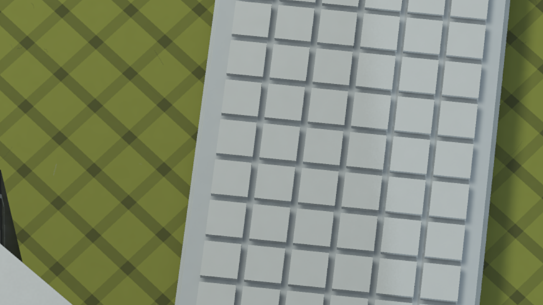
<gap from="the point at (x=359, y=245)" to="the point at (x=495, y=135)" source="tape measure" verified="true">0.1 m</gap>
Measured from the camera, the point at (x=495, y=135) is 2.06 m away.
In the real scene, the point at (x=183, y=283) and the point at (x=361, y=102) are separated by 0.14 m, point to point.
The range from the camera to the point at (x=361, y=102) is 2.06 m.
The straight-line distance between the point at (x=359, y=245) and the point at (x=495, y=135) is 0.1 m.
